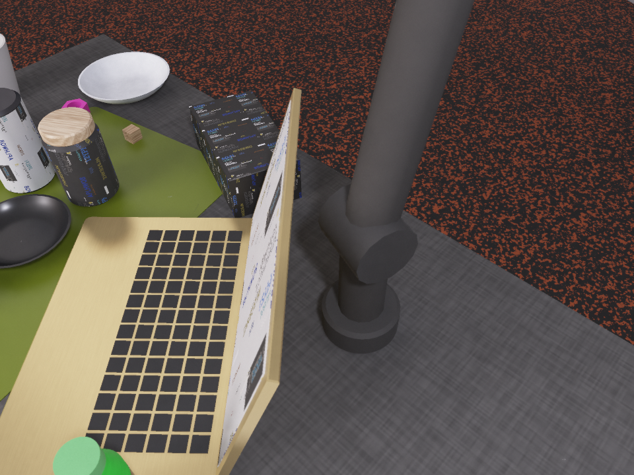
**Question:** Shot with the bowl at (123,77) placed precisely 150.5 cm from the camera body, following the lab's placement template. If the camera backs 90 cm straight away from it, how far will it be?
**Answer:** That would be 240.5 cm.

